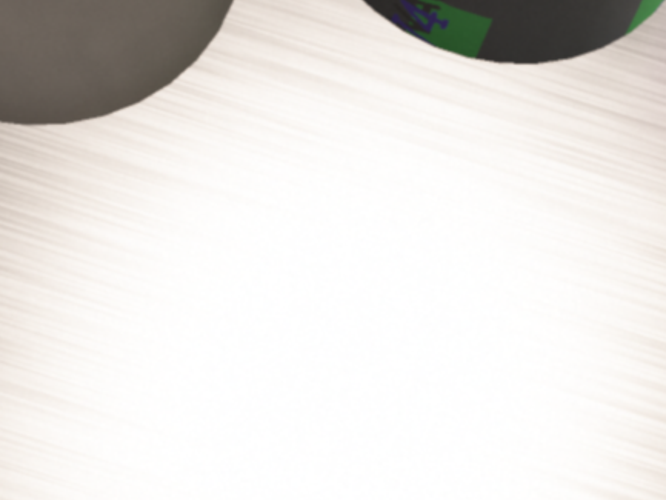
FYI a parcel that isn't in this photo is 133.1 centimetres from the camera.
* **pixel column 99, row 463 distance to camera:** 99.2 centimetres
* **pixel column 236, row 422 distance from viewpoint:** 100.1 centimetres
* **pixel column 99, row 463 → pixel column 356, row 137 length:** 8.9 centimetres
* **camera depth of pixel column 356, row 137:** 103.2 centimetres
